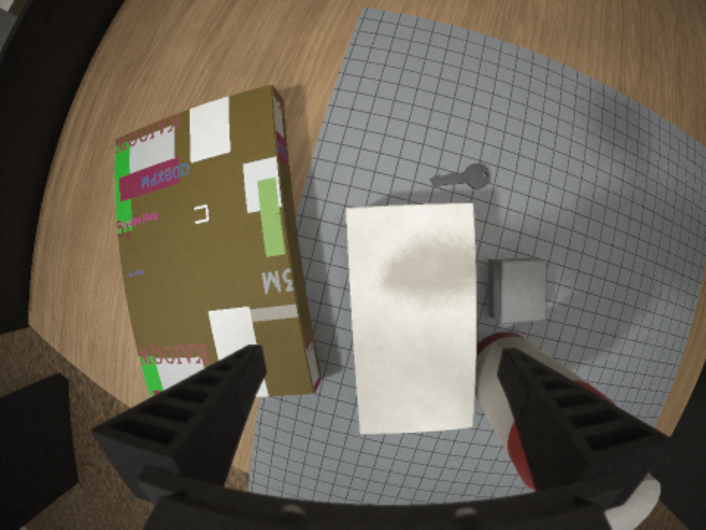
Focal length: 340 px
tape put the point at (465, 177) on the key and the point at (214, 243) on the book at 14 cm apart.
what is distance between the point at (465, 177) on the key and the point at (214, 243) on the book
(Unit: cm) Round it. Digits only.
14
